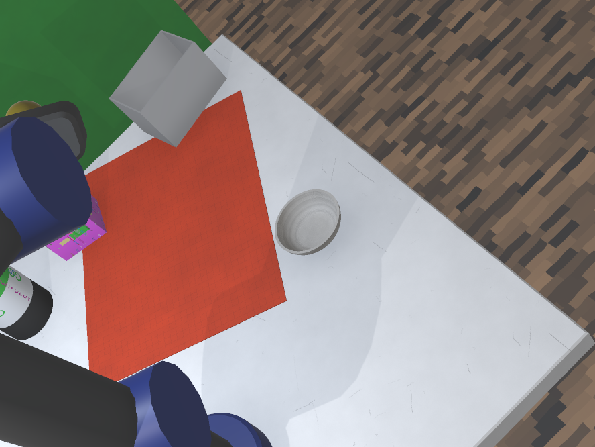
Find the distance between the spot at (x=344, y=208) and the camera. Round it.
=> 1.13 m, roughly.
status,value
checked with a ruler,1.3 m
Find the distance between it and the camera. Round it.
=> From what you told me, 1.3 m.
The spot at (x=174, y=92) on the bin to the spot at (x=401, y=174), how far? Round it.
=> 0.84 m
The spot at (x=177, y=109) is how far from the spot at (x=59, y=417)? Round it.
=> 0.71 m
